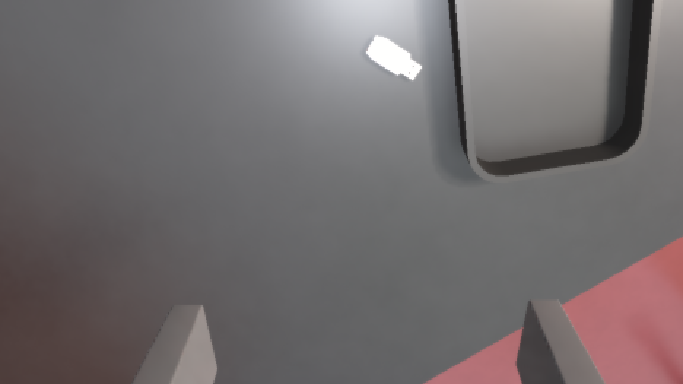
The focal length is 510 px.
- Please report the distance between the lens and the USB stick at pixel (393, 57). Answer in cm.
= 38.7
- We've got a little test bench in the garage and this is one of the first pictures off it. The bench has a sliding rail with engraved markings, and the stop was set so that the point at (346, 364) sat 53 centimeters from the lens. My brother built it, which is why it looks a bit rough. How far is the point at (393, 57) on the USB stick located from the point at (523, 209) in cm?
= 17.9
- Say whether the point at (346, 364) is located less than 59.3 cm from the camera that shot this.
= Yes
